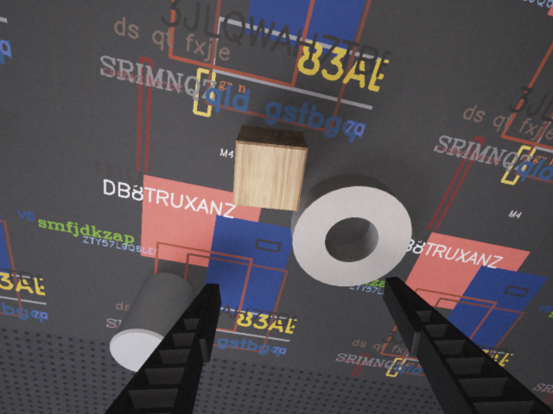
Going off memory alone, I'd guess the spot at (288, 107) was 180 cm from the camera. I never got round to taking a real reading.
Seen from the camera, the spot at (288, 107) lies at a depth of 17.1 cm.
